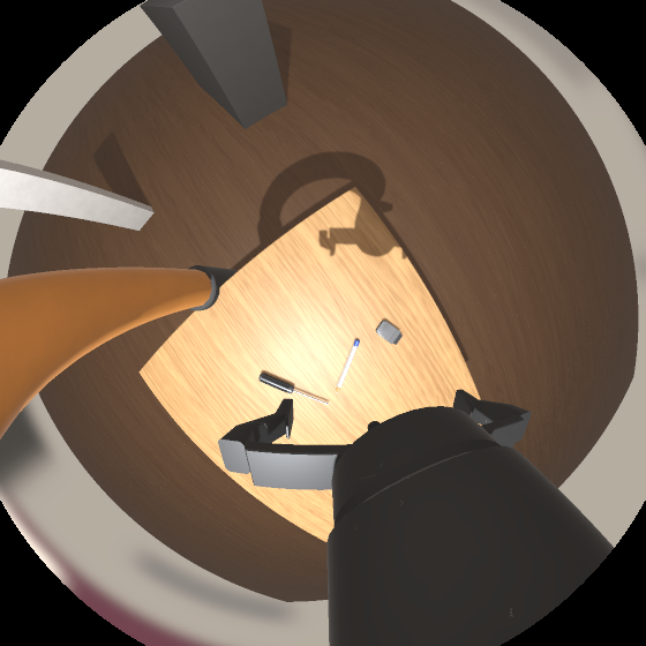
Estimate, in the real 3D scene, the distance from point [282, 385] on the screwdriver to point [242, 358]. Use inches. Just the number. 3.8
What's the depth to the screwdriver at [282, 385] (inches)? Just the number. 16.8
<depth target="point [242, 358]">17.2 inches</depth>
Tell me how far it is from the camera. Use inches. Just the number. 17.2
